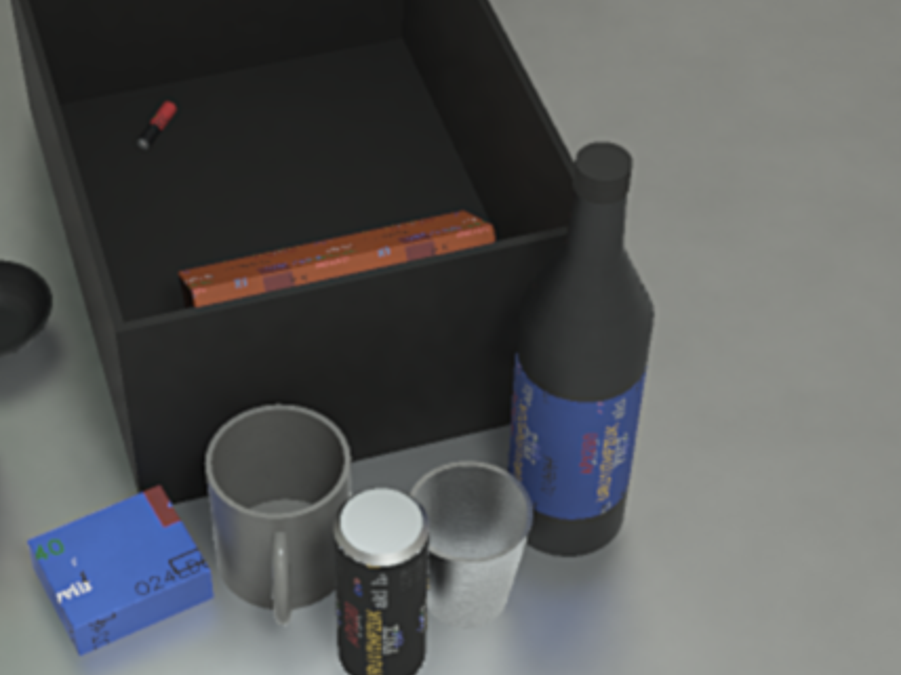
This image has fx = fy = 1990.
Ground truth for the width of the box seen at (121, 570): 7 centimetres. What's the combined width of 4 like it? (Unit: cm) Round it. 28 centimetres
